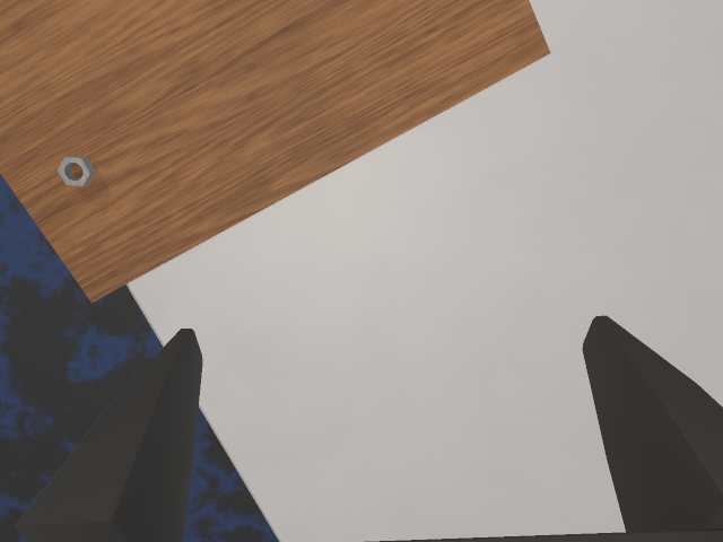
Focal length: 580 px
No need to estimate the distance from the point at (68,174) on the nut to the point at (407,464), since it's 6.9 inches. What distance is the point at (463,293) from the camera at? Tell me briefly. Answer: 8.9 inches from the camera.
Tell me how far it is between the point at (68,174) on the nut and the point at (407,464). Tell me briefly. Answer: 6.9 inches
